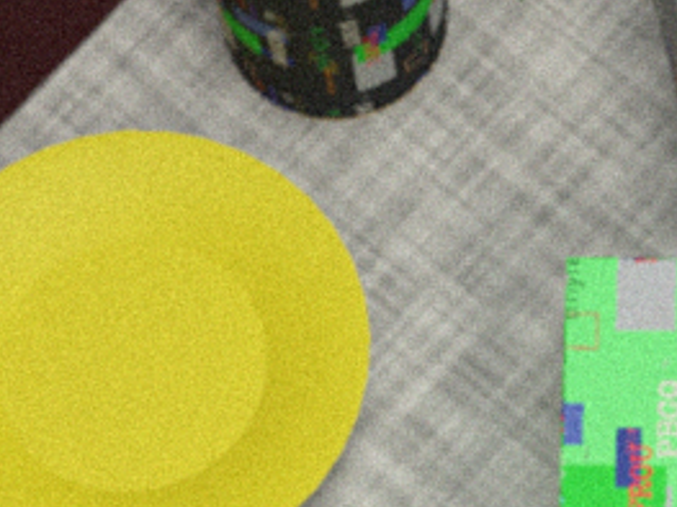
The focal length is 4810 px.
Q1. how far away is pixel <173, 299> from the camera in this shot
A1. 1.55 meters

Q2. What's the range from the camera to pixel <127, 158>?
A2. 1.56 meters

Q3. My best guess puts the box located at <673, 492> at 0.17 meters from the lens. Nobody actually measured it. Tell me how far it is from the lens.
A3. 1.42 meters

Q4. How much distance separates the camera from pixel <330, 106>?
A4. 1.56 meters

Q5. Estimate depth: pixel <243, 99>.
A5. 1.58 meters

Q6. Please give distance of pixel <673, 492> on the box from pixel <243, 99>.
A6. 0.23 meters

